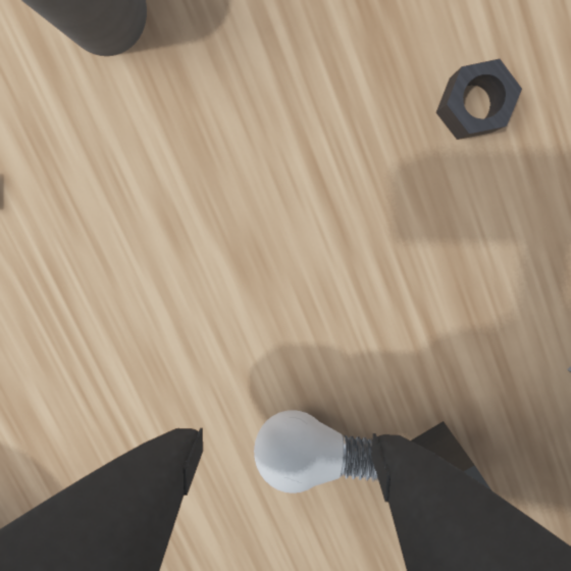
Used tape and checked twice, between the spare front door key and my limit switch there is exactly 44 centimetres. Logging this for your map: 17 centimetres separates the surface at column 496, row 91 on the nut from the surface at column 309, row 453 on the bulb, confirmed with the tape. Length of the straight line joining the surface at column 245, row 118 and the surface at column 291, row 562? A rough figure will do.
About 22 centimetres
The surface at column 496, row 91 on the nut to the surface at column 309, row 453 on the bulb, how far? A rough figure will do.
17 centimetres
